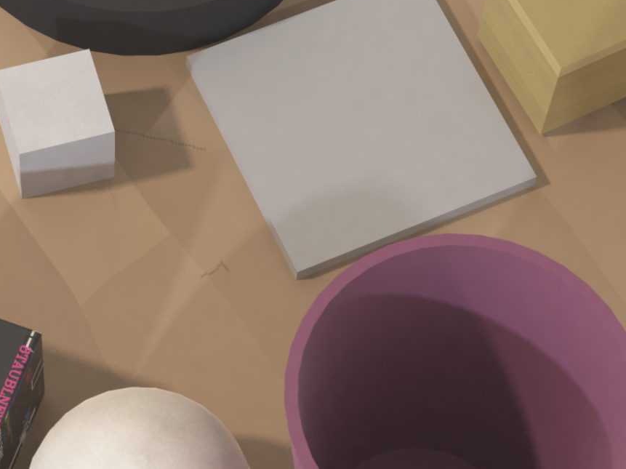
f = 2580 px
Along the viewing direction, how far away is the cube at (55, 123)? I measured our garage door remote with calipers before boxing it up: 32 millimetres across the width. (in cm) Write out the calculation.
Real size ≈ 3.0 cm
Opposite edges: (3, 136), (107, 111)
Size in the image = sqrt((107 - 3)^2 + (136 - 111)^2) = 107 px
Depth = focal length * real size / size in the image = 2580 * 3.0 / 107 = 72.3 cm
